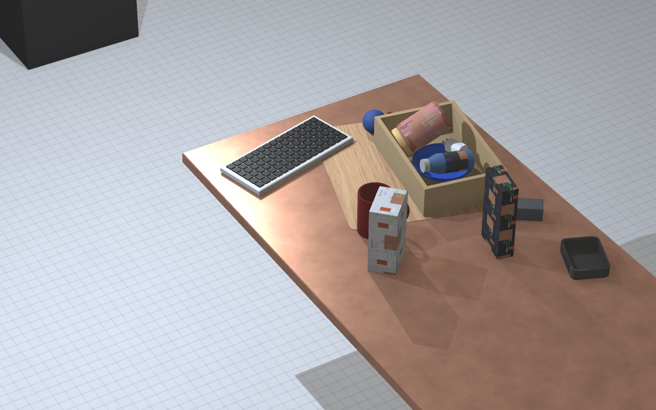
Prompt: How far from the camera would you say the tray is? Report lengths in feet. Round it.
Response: 14ft.

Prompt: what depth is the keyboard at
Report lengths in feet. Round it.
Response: 15ft.

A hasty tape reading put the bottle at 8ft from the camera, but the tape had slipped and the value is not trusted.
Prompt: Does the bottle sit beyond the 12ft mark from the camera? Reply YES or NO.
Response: YES.

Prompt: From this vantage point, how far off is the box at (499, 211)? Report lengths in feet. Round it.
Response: 13ft.

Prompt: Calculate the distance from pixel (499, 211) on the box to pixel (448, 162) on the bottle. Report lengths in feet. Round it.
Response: 1ft.

